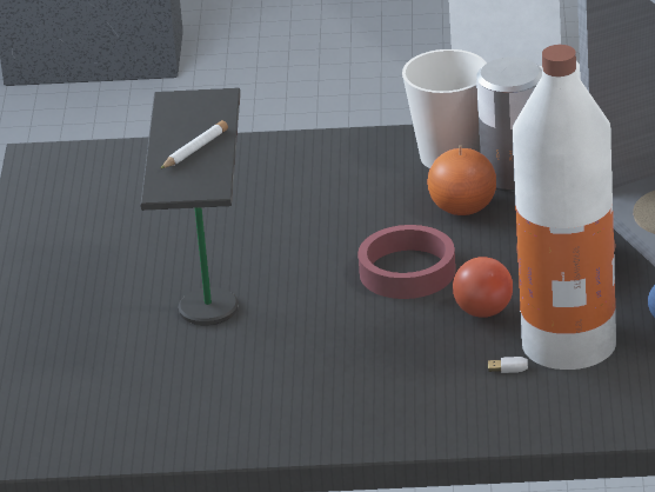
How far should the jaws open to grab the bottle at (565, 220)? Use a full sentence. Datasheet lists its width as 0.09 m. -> In reality, the bottle at (565, 220) is 0.09 m wide.
